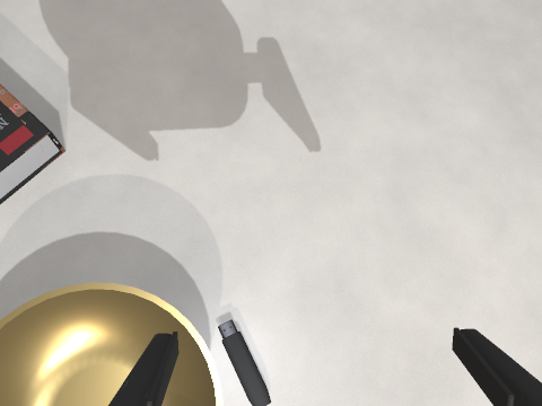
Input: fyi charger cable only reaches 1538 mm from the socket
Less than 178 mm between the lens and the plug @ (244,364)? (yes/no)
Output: No.
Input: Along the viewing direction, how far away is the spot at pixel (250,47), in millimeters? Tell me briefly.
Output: The spot at pixel (250,47) sits 303 mm from the camera.
